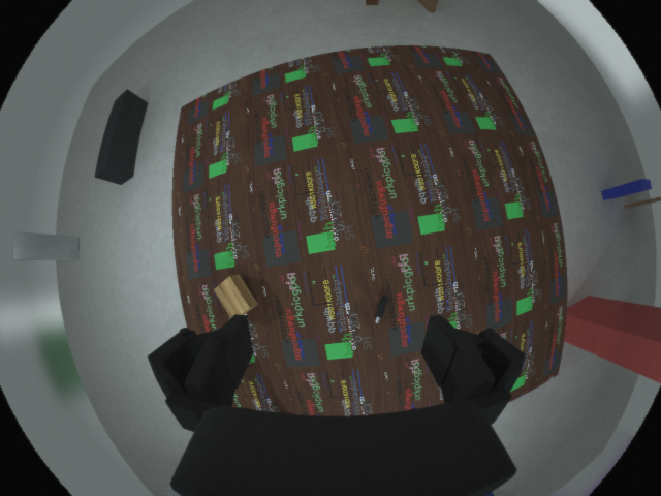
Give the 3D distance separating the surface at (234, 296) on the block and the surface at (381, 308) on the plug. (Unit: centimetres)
23.2 centimeters.

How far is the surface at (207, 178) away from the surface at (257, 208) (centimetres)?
14 centimeters.

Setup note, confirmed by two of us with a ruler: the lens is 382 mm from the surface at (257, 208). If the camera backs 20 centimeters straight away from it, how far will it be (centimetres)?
58.2 centimeters.

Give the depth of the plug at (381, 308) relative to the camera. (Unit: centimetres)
33.8 centimeters.

